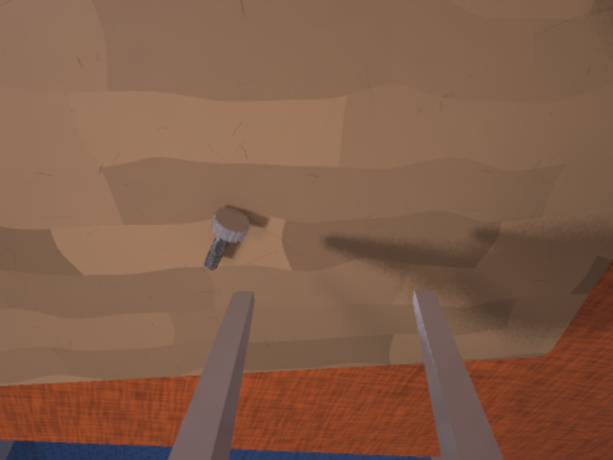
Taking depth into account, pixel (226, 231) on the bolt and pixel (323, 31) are 0.08 meters apart.
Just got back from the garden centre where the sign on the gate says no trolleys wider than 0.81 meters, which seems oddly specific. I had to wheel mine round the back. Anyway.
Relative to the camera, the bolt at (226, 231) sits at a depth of 0.16 meters.
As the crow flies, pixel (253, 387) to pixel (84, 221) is 0.15 meters.
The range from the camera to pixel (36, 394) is 0.25 meters.
